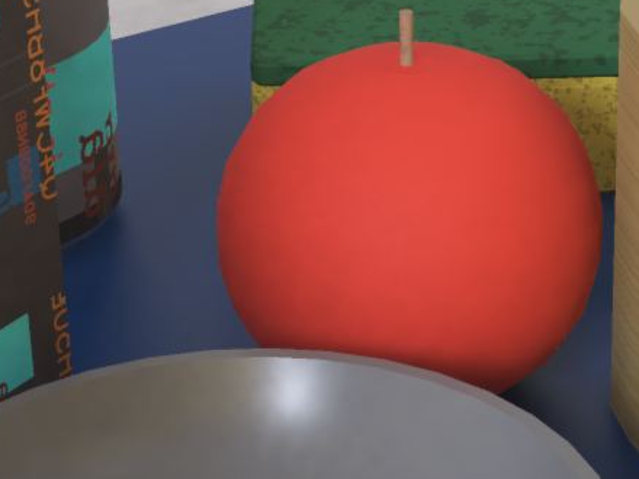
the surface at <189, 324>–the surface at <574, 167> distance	3.8 in
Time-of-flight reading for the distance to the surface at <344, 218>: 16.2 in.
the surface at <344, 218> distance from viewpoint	16.2 in
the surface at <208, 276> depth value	19.6 in
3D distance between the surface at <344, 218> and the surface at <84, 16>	4 in
